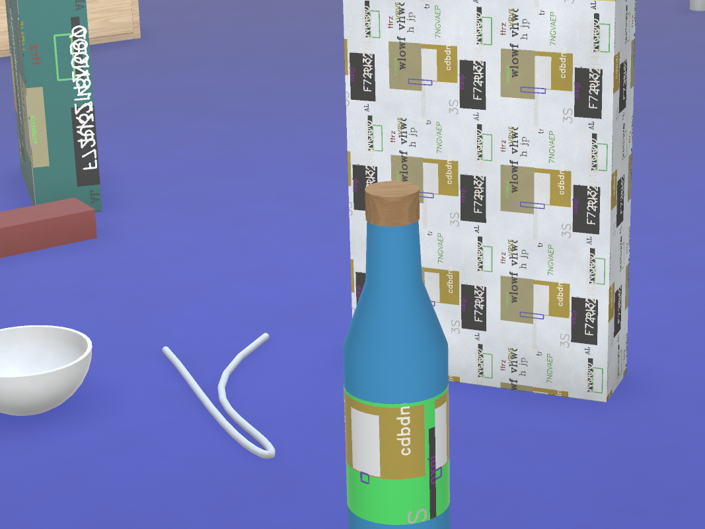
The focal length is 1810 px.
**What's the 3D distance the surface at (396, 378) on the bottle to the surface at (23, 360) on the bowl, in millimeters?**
They're about 430mm apart.

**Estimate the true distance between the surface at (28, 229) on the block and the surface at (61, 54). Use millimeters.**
About 173mm, straight-line.

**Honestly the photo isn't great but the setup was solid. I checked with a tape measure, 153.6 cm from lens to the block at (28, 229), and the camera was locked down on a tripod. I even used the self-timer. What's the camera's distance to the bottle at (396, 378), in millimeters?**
It's 948mm away.

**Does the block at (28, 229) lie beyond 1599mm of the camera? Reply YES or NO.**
NO.

